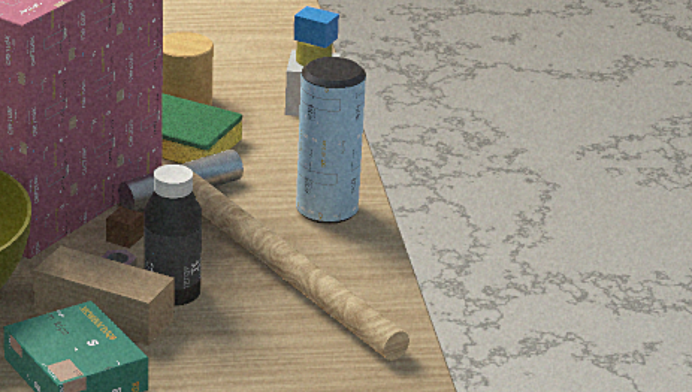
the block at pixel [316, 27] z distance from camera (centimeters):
196
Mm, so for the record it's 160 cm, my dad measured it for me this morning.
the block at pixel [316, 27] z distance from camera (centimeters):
160
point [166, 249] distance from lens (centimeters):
137
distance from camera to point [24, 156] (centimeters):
139
